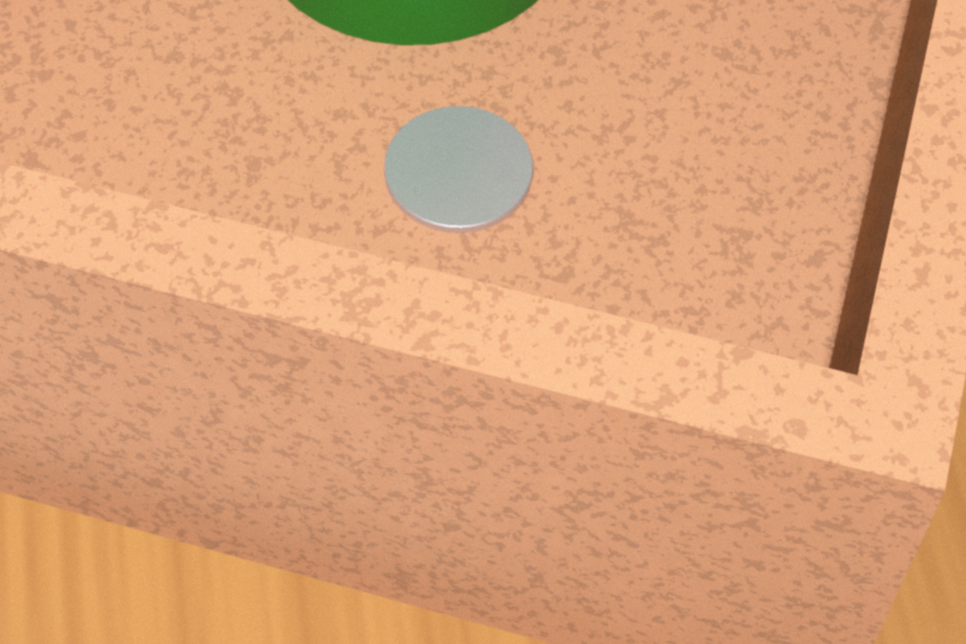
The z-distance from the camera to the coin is 34.7 centimeters.
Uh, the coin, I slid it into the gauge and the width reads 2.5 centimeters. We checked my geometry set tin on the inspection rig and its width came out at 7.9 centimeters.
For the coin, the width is 2.5 centimeters.
